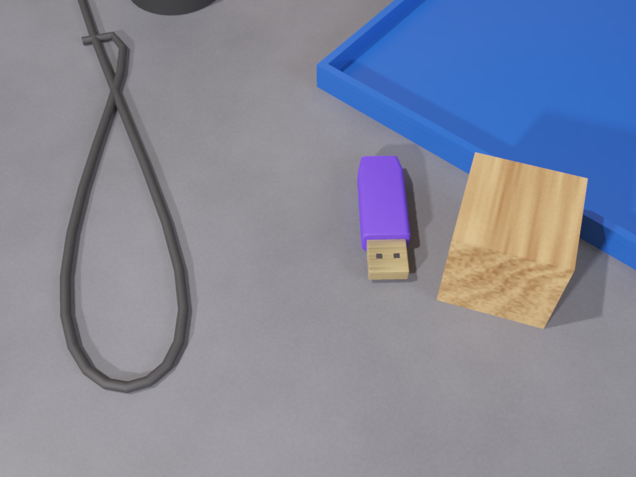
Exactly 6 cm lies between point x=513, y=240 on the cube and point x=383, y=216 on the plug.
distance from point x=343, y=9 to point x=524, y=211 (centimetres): 18
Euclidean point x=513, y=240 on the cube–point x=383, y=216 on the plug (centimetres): 6
